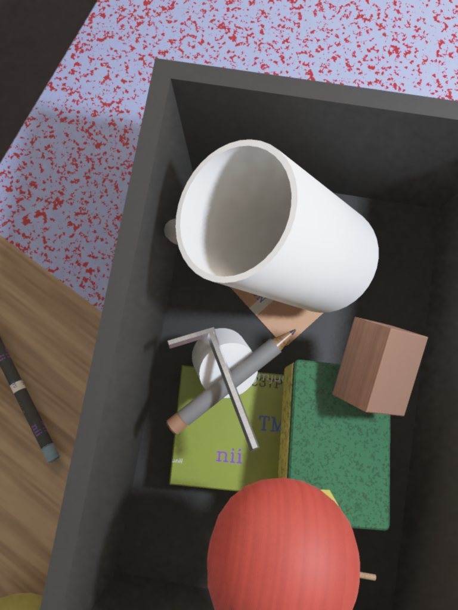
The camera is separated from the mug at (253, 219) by 0.31m.
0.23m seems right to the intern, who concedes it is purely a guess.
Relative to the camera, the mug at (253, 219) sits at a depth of 0.31m.
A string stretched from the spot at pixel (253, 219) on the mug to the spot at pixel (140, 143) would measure 0.09m.
